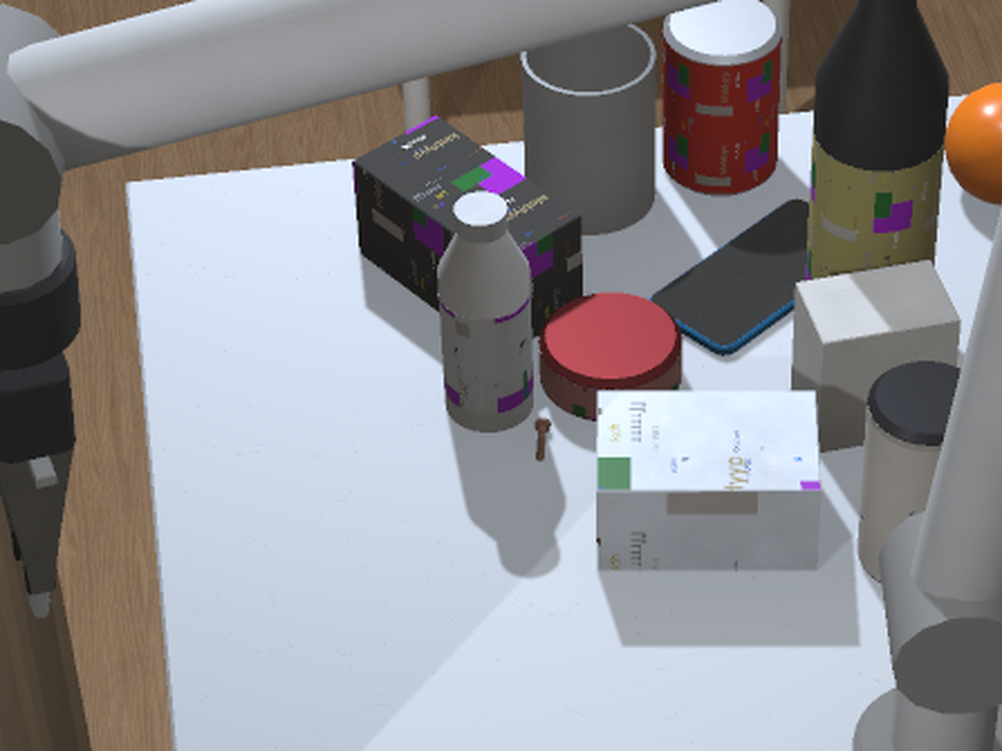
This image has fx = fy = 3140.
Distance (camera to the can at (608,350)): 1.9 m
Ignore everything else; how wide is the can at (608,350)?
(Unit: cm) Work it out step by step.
Depth = 190.0 cm (your figure)
Edges: (540, 375), (677, 326)
Apparent size = √((677 - 540)² + (375 - 326)²) = 145 px
Real size = depth · apparent size / focal length = 190.0 · 145 / 3140 = 8.8 cm
